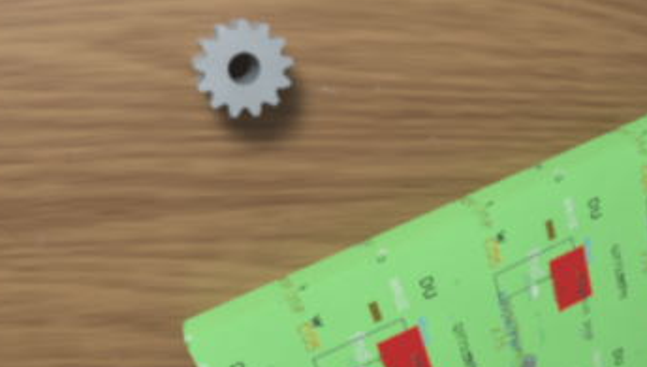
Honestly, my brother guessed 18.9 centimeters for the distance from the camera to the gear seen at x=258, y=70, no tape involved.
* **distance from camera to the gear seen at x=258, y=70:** 21.8 centimeters
